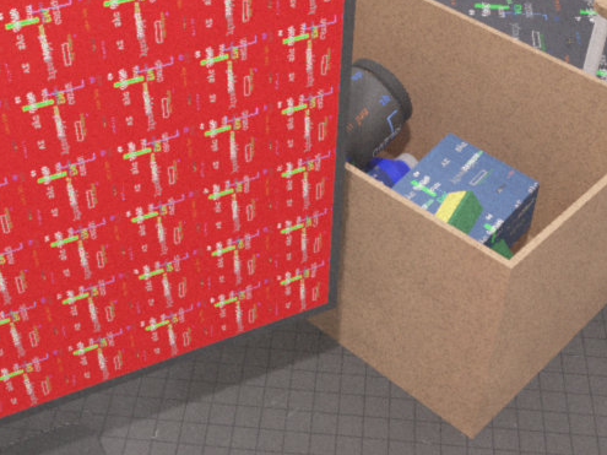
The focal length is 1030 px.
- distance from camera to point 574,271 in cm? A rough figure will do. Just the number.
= 90
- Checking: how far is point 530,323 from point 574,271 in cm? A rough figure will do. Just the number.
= 7
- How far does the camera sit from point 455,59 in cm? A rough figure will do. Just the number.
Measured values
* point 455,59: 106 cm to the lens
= 106
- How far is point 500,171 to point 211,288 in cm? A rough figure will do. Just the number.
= 37
